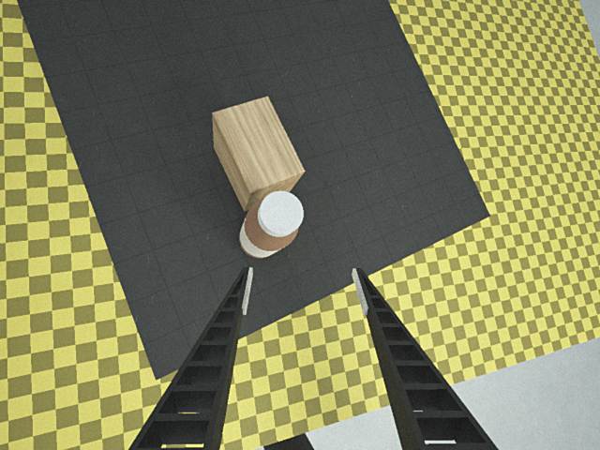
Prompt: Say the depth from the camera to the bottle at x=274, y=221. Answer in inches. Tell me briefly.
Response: Depth: 7.8in.

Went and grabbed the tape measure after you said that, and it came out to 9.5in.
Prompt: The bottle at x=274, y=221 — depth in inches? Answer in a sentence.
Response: The depth is 9.5in.

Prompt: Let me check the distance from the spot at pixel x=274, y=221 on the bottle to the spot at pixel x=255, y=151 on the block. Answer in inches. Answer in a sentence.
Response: I get 4.3in.

